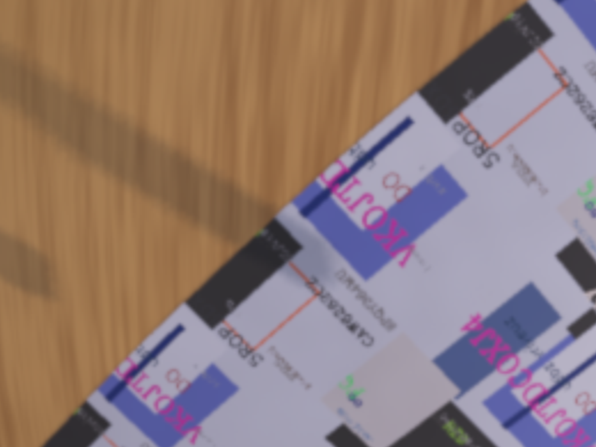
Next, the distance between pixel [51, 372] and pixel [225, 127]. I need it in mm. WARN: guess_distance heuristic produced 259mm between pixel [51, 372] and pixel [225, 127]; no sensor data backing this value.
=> 85
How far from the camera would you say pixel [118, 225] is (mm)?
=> 169
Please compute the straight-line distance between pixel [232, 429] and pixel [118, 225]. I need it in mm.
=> 61
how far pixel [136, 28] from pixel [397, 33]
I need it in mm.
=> 61
